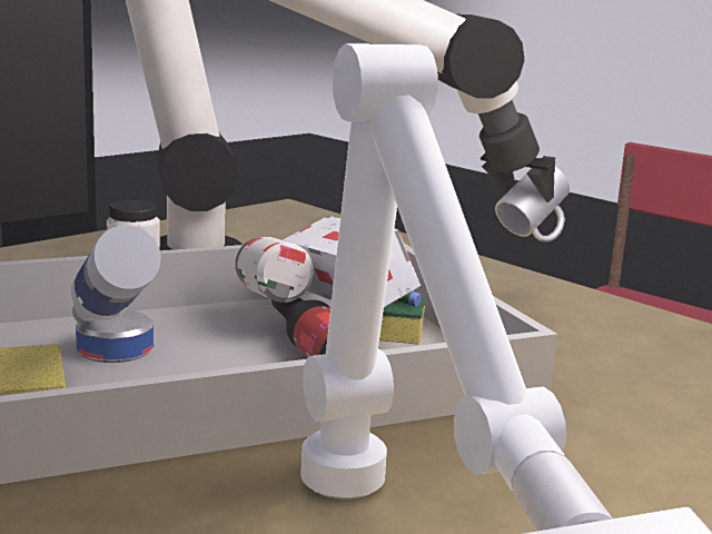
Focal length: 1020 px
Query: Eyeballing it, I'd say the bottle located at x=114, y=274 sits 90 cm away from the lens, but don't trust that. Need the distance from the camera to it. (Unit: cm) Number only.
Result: 91
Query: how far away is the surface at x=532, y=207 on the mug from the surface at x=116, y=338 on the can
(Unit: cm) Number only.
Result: 68
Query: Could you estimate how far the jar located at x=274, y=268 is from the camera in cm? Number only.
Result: 116
